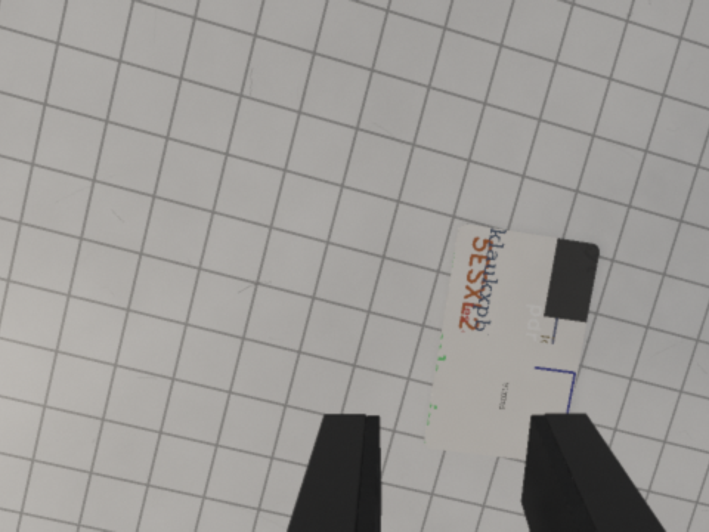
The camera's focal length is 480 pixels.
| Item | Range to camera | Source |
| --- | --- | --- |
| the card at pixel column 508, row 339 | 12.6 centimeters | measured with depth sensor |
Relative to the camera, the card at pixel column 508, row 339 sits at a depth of 12.6 centimeters.
